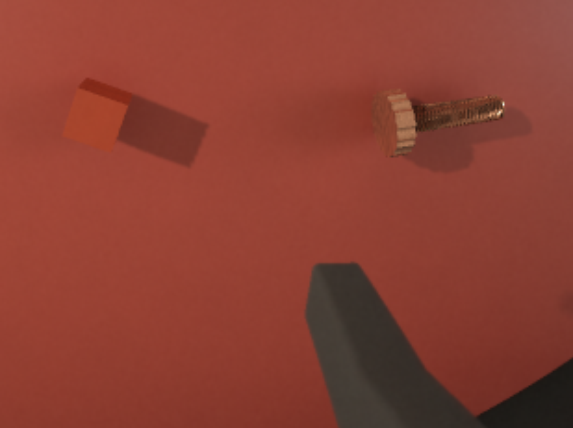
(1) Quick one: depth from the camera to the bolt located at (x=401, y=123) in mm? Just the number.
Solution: 247
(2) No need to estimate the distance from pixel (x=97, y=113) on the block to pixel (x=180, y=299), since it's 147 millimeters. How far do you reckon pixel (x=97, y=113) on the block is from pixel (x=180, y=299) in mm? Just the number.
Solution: 147
